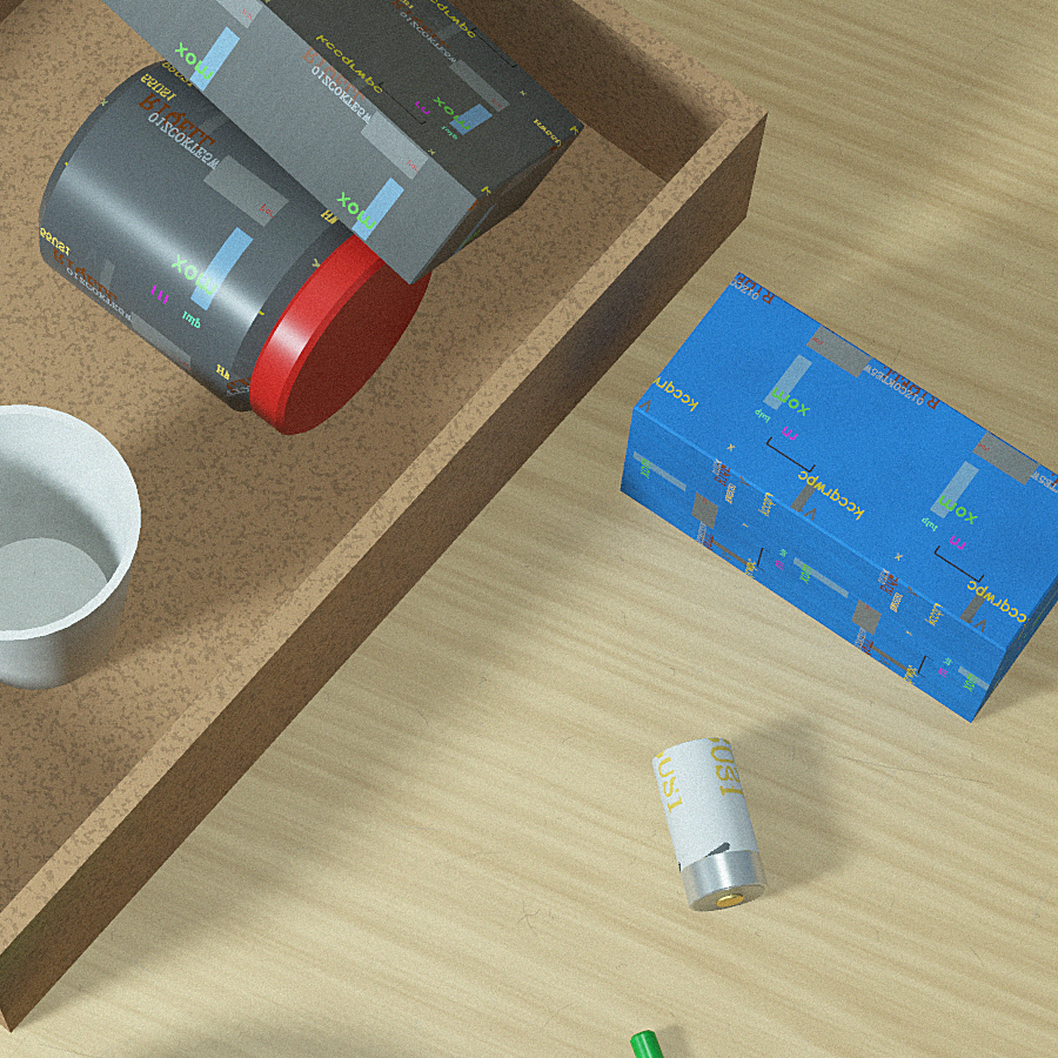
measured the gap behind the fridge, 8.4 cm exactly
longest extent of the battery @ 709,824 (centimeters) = 5.4
